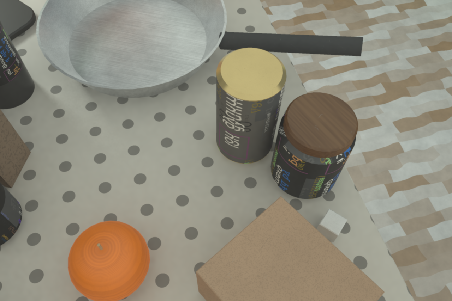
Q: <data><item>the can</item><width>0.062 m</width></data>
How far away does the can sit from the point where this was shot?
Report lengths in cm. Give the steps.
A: Real span: about 6.2 cm (given)
Opposite edges: (216, 105), (280, 106)
Span in the image = sqrt((280 - 216)^2 + (106 - 105)^2) = 64 px
Focal length: about 420 px
Distance from the camera = focal length * real span / span in the image = 420 * 6.2 / 64 = 40.7 cm
